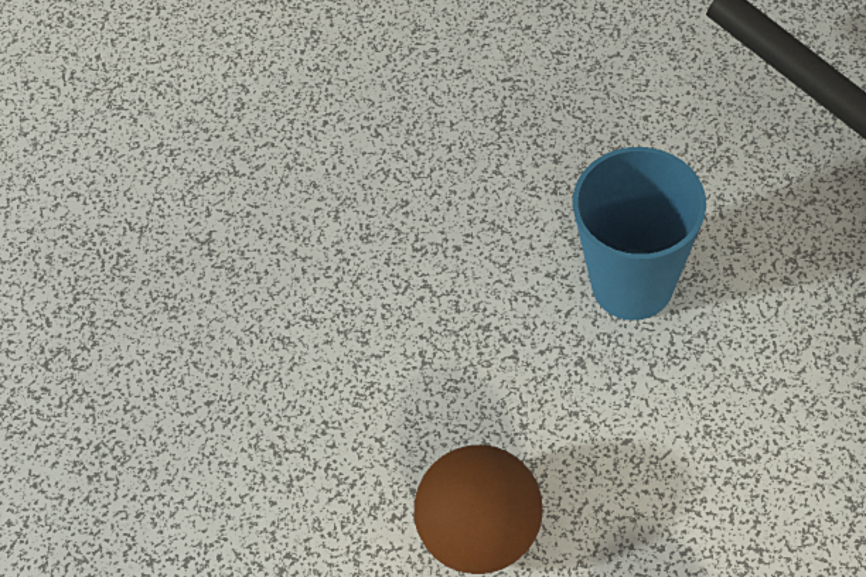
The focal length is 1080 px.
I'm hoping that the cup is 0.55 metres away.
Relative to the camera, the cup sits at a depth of 0.635 metres.
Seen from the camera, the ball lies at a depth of 0.525 metres.
